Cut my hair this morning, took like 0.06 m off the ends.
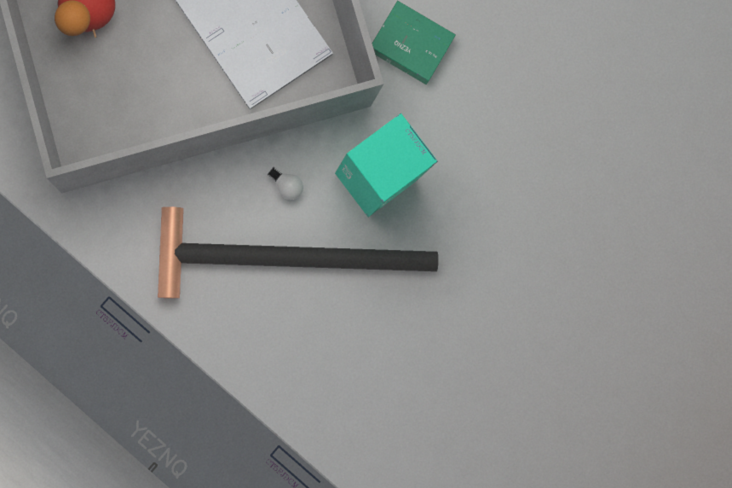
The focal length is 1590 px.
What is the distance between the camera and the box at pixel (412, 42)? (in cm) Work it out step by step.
Physical size: about 8.4 cm
Endpoints: (383, 25), (441, 59)
Size in the image = sqrt((441 - 383)^2 + (59 - 25)^2) = 67 px
Distance from the camera = focal length * physical size / size in the image = 1590 * 8.4 / 67 = 199.3 cm
